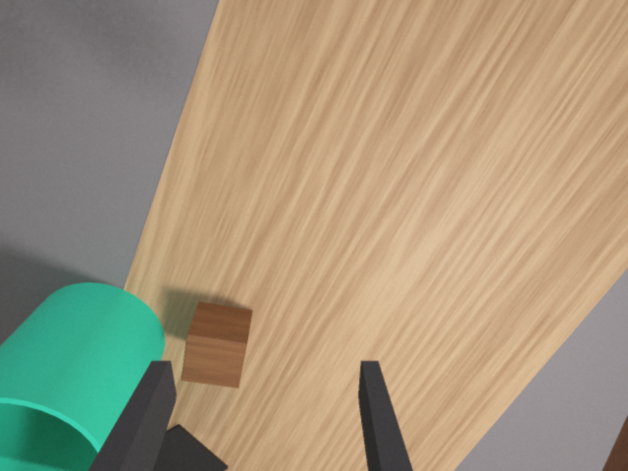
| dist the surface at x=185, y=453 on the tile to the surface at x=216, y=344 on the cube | 0.14m |
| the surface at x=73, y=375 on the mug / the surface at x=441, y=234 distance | 0.21m |
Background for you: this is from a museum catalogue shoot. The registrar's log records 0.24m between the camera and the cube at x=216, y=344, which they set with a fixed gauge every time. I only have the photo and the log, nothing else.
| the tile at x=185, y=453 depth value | 0.32m |
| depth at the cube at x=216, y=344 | 0.24m |
